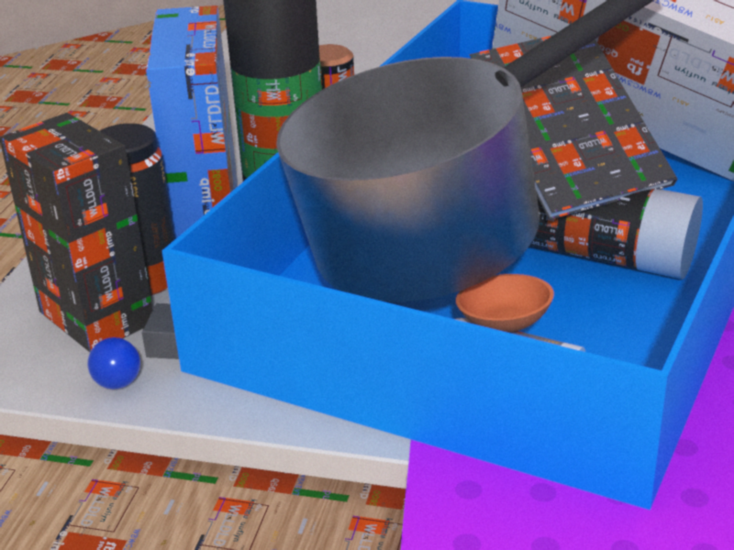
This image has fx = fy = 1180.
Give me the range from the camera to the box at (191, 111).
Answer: 106.4 centimetres
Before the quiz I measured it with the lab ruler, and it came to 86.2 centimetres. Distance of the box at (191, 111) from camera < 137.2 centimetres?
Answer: yes
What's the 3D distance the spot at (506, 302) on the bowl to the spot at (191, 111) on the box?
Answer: 27.1 centimetres
